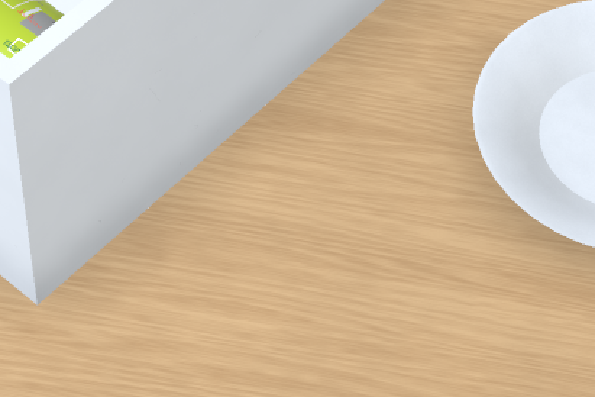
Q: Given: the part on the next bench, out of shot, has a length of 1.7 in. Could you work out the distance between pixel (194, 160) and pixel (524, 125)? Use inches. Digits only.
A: 6.5
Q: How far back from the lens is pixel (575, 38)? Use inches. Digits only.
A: 42.2
